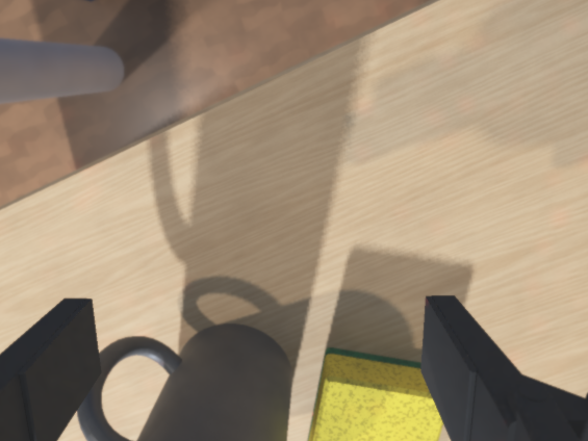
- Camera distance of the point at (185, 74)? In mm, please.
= 1048
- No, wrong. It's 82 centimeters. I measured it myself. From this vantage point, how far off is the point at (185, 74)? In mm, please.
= 820
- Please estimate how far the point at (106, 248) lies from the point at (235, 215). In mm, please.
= 59
